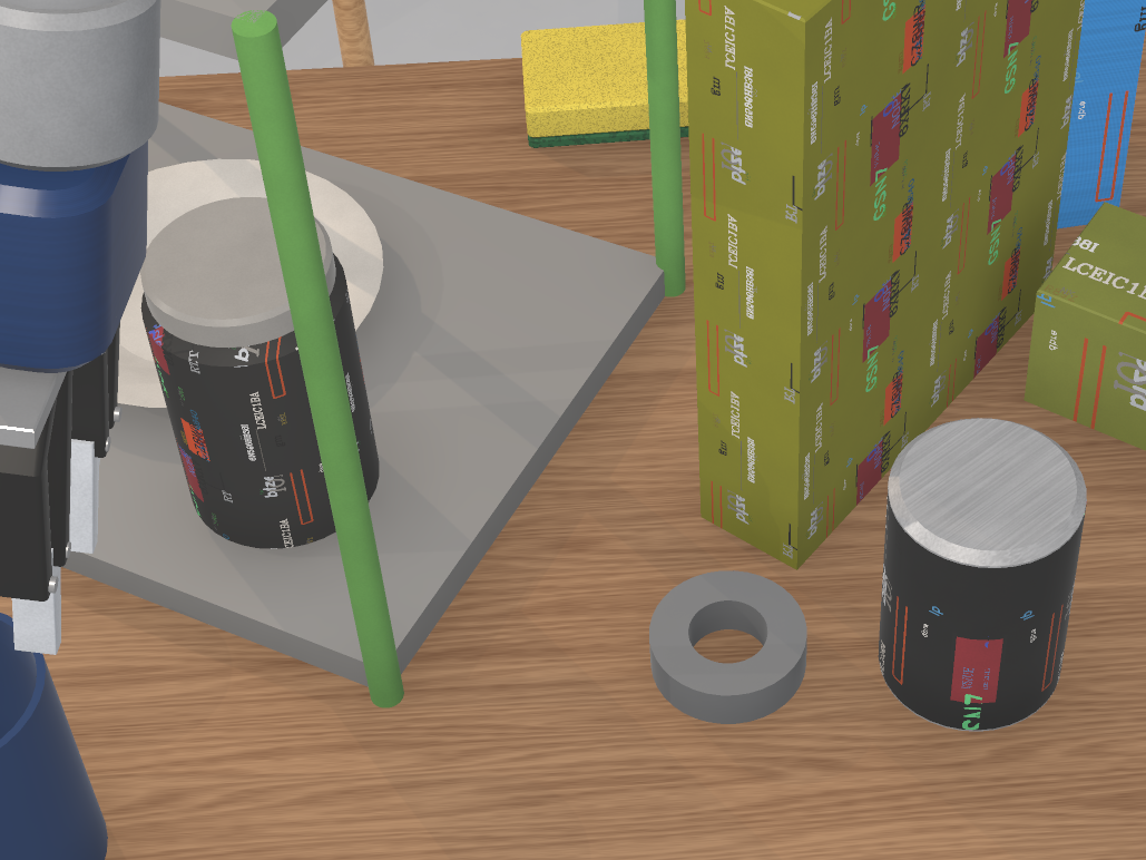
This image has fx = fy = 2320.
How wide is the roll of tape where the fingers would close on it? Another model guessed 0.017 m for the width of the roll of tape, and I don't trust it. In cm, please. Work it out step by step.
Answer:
Distance: about 92.7 cm
Endpoints: (649, 647), (805, 647)
Apparent size = 805 - 649 = 156 px
True size = distance * apparent size / focal length = 92.7 * 156 / 2320 = 6.2 cm
